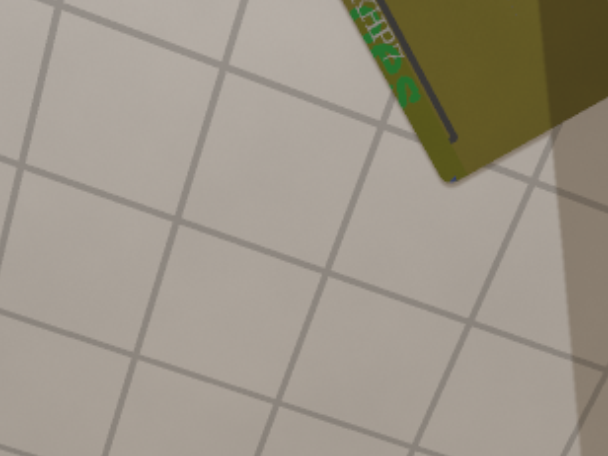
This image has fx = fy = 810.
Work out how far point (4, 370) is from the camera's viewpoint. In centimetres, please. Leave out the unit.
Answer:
22.5
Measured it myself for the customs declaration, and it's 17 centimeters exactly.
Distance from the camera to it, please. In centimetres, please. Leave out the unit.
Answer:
17
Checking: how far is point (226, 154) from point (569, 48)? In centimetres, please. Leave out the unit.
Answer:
6.6
